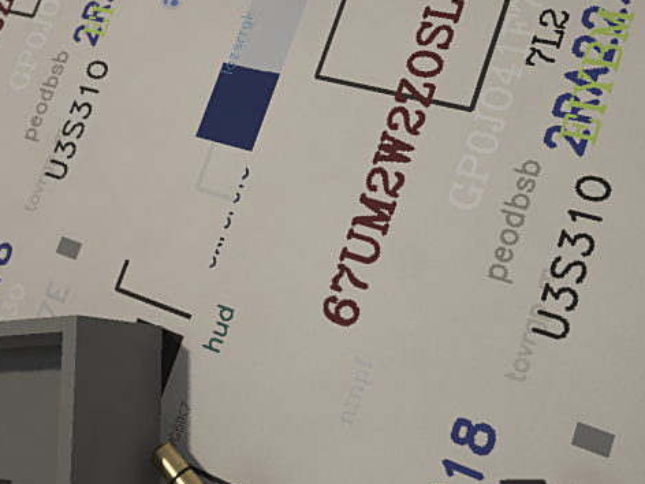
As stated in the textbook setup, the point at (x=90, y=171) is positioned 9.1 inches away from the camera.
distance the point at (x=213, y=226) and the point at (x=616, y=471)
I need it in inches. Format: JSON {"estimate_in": 5.8}
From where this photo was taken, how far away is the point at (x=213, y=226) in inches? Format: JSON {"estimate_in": 8.4}
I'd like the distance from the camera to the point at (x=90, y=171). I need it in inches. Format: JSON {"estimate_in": 9.1}
